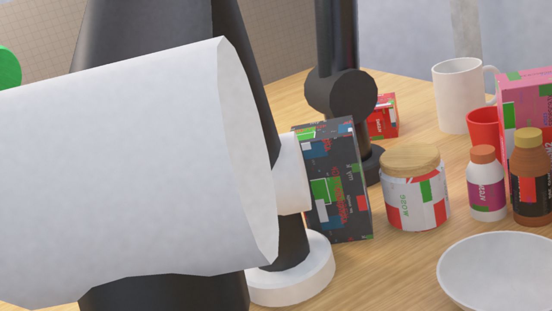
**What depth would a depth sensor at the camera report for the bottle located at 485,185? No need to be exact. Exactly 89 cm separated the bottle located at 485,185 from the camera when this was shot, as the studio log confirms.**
89 cm.

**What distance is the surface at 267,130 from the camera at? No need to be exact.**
About 75 cm.

